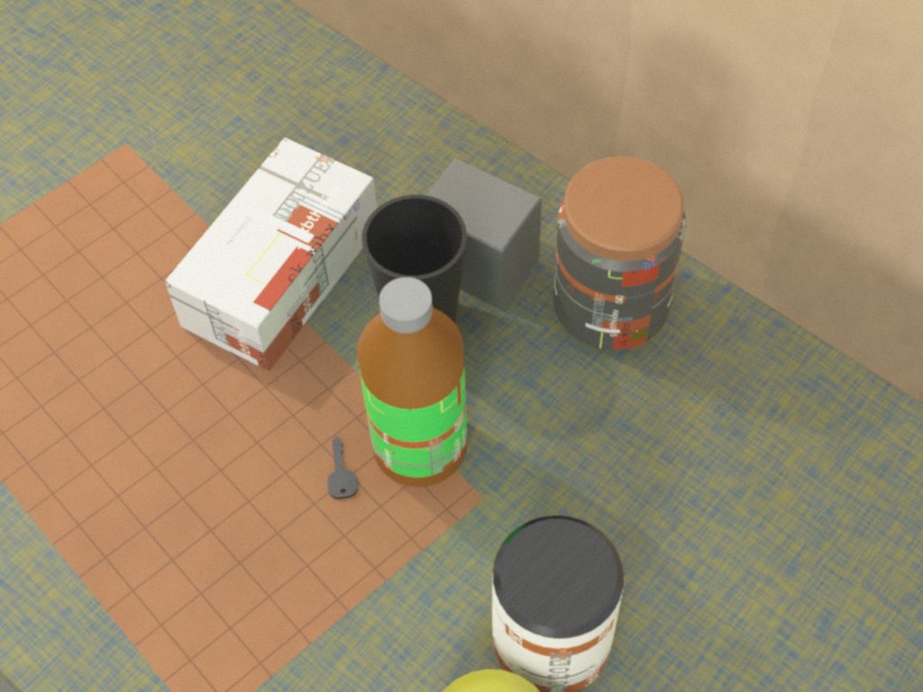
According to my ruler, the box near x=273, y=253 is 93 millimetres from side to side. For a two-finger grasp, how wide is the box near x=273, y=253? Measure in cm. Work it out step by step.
Real span = 9.3 cm (given)
No estimate is needed, so the answer is 9.3 cm.
